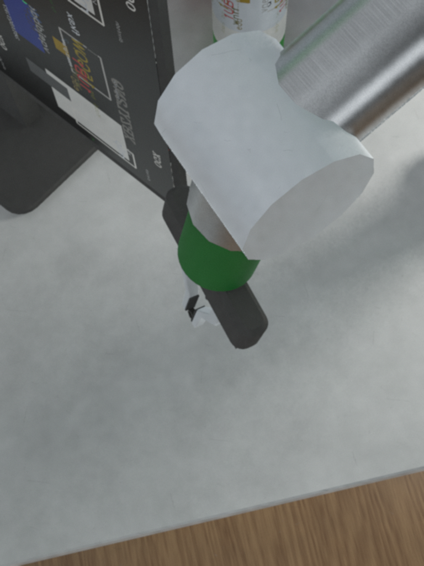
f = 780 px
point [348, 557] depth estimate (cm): 151.3
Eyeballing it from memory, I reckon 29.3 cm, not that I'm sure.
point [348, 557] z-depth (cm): 151.3
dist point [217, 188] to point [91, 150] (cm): 51.1
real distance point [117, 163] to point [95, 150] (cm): 17.5
